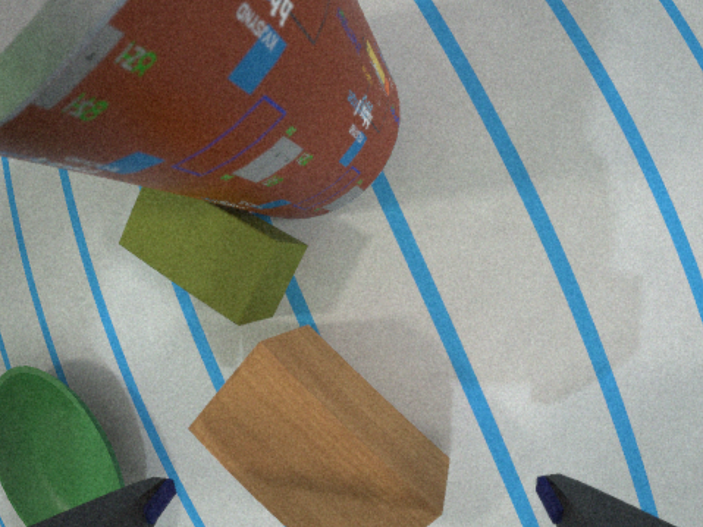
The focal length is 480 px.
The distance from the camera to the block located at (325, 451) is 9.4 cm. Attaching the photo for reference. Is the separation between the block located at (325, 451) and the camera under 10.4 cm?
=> Yes
